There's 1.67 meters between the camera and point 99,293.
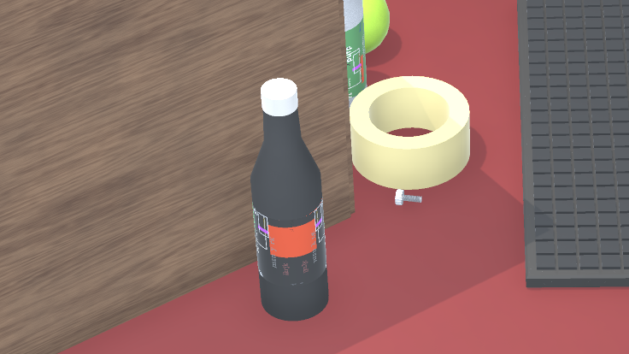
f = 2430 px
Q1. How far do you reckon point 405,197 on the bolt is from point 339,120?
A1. 0.1 meters

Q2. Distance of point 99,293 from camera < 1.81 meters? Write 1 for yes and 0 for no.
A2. 1

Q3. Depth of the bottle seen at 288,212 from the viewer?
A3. 1.63 meters

